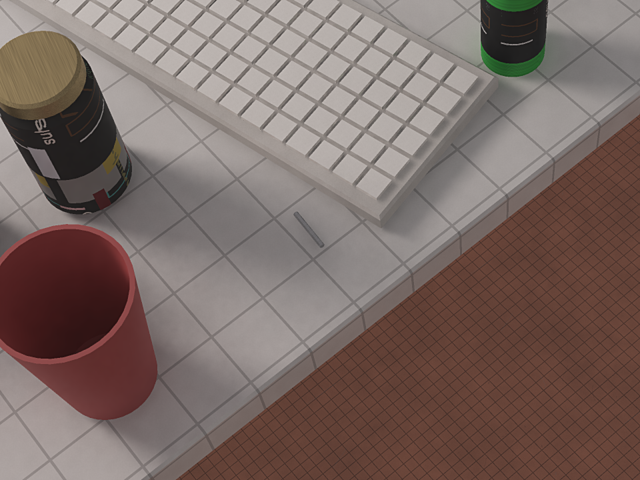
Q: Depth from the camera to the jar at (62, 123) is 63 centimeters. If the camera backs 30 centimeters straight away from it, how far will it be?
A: 93 centimeters
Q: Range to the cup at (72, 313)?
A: 64.4 centimeters
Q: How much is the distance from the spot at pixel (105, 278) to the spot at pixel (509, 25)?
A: 24.4 centimeters
